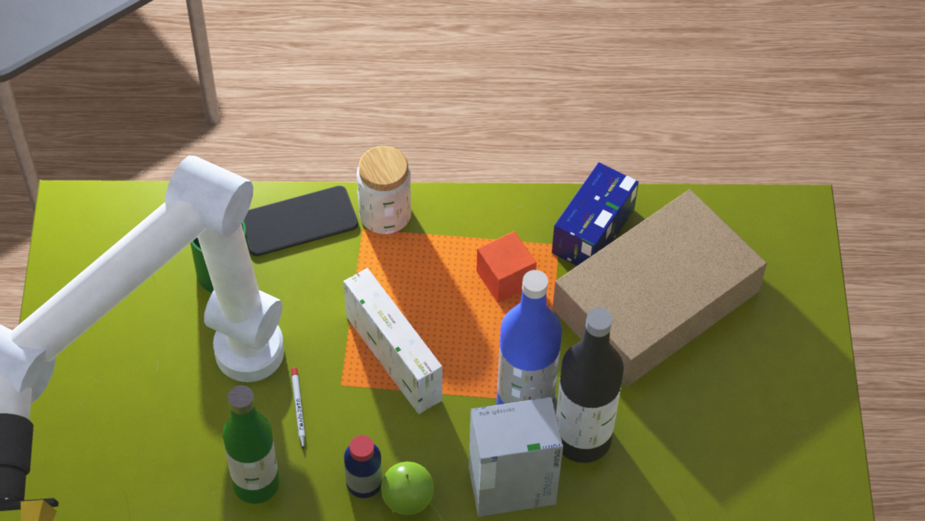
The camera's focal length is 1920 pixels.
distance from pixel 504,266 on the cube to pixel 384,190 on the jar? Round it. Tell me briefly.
approx 0.2 meters
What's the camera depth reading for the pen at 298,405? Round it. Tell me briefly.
It's roughly 2.5 meters from the lens.
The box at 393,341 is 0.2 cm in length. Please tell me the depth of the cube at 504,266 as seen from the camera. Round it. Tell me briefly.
It's 2.6 meters away.
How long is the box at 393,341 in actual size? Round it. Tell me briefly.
That 0.2 cm doesn't fit this picture. I'd estimate 0.2 meters.
